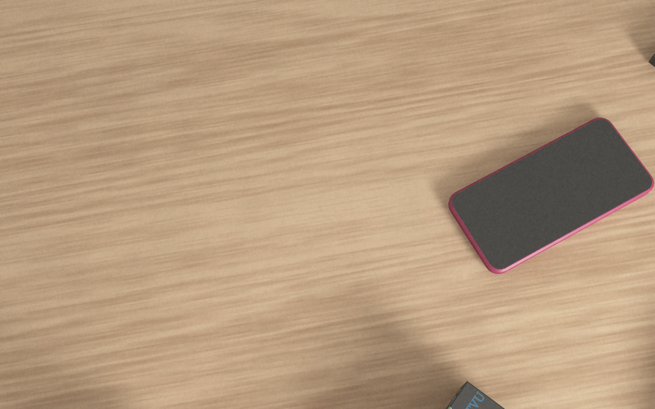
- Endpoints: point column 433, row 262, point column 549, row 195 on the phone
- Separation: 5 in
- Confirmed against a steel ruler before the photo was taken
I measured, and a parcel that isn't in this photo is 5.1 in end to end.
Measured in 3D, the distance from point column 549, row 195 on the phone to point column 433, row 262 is 5 in.
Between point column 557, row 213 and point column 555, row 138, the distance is 3 in.
